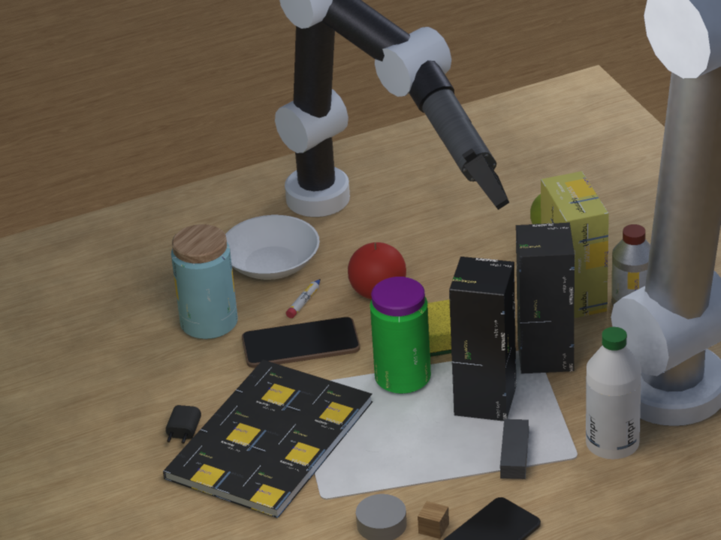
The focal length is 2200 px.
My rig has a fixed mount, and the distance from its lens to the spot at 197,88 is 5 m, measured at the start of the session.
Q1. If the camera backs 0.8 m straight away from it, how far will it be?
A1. That comes to 5.8 m.

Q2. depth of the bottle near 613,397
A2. The camera is 2.65 m from the bottle near 613,397.

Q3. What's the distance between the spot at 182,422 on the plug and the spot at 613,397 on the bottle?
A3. Straight line: 0.55 m.

